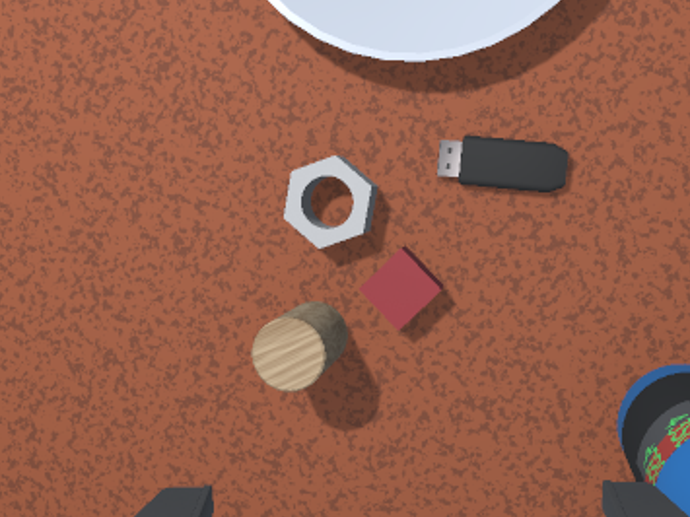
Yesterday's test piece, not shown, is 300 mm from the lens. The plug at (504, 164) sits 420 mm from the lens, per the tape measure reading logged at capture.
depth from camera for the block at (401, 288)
Roughly 426 mm
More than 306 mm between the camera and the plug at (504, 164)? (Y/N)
Y
